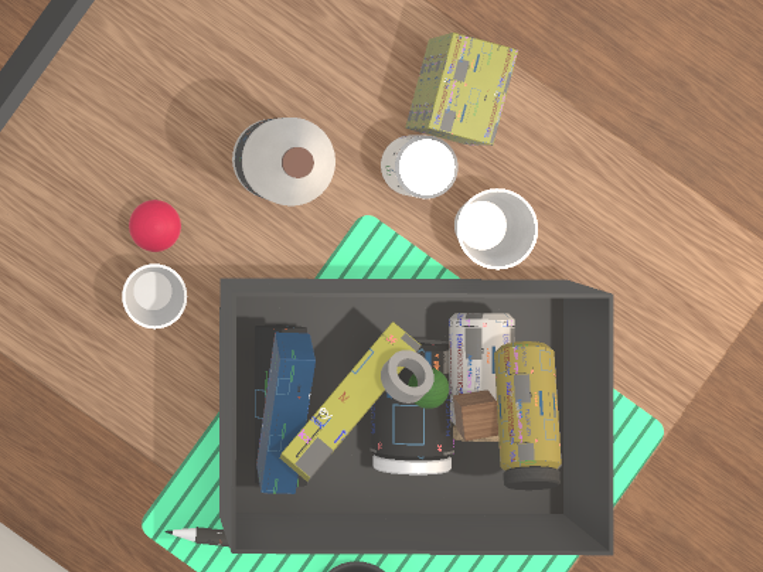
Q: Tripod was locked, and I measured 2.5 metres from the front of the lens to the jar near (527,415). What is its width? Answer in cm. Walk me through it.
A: Depth = 250.0 cm (as stated)
Edge pixels: (497, 417), (556, 414)
Apparent span = √((556 − 497)² + (417 − 414)²) = 59 px
Focal length ≈ 2240 px
Physical span = depth × apparent span / focal length = 250.0 × 59 / 2240 = 6.6 cm
